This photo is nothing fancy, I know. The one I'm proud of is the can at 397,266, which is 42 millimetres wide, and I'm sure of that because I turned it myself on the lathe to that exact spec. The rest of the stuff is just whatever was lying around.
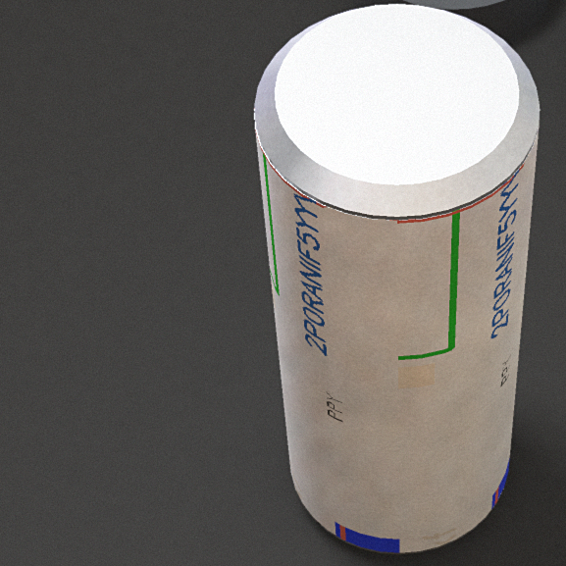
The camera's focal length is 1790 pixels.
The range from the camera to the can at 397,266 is 271 millimetres.
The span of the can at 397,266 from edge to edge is 42 millimetres.
